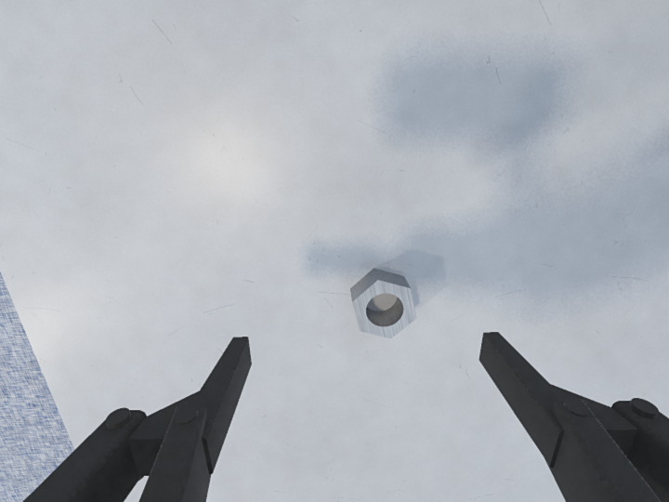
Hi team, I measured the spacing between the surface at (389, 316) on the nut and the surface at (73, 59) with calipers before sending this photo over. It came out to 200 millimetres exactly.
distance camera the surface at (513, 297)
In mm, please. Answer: 191 millimetres.
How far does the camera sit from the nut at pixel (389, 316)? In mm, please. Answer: The camera is 184 millimetres from the nut at pixel (389, 316).
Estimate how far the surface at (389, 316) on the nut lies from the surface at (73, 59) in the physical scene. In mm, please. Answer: That's given as 200 millimetres.
